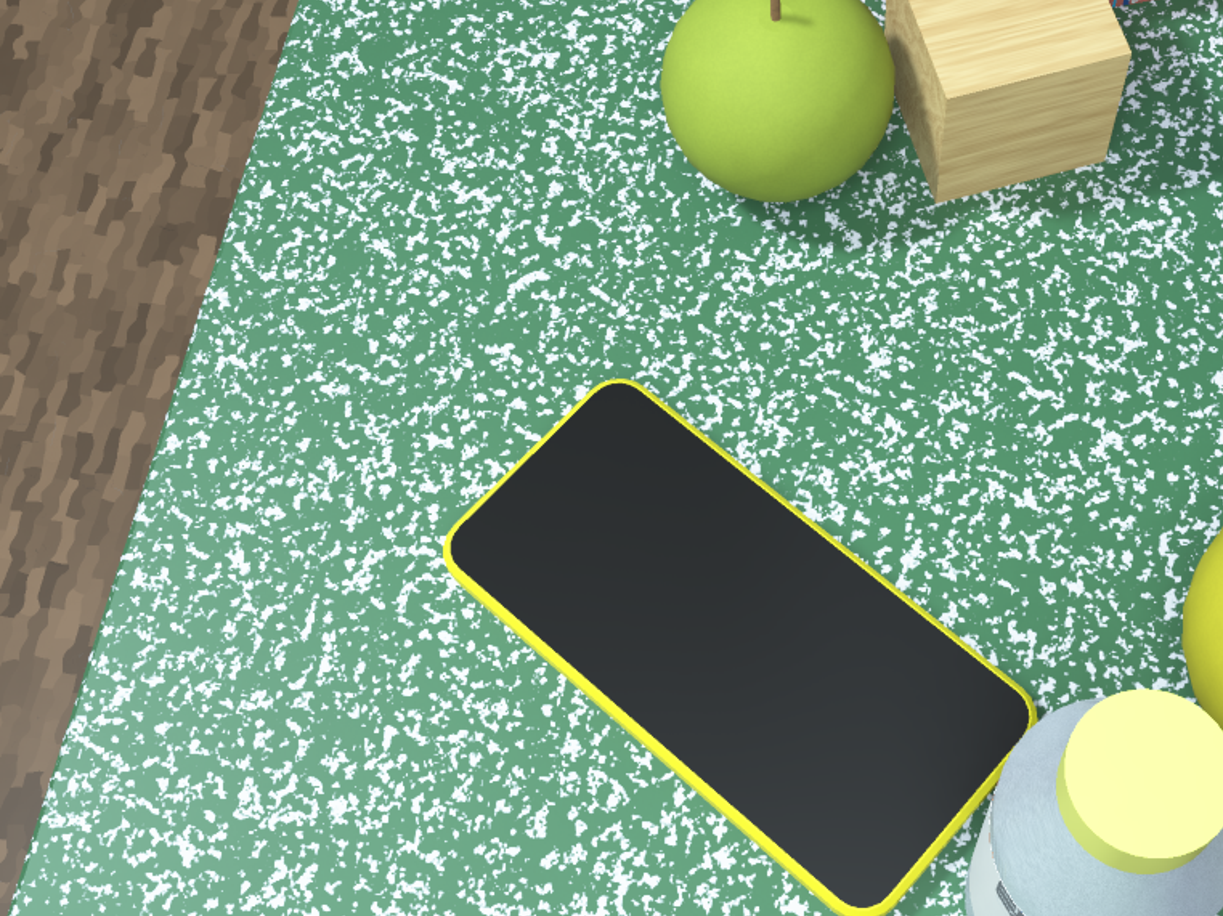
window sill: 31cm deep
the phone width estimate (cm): 6.8
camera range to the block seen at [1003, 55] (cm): 46.5
